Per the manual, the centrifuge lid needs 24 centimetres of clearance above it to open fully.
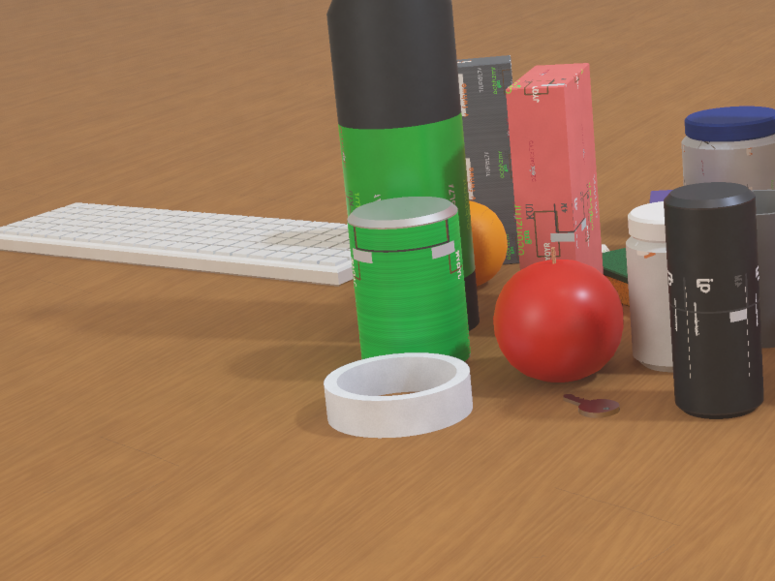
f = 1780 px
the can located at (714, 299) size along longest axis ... 14 centimetres
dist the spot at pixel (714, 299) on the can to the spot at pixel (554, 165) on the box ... 21.1 centimetres
